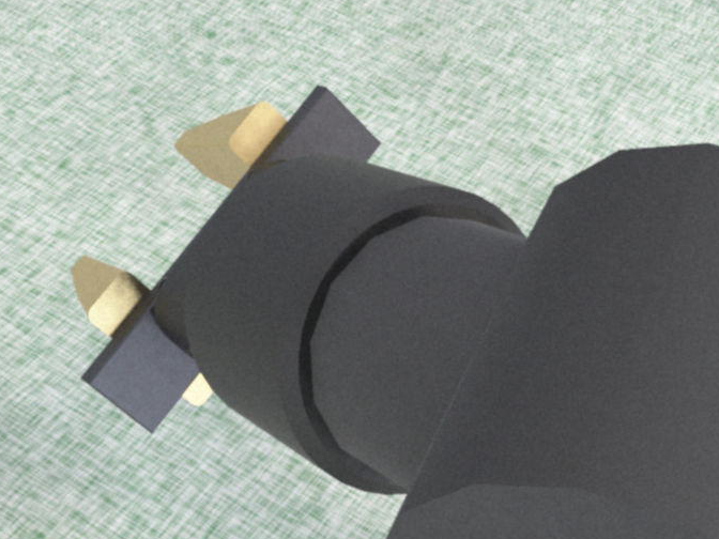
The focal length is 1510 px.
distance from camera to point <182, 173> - 38.2 in.
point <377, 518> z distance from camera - 31.1 in.
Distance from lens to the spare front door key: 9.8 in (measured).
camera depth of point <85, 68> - 41.1 in.
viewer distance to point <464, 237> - 10.8 in.
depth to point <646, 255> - 8.8 in.
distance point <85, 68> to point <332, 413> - 31.5 in.
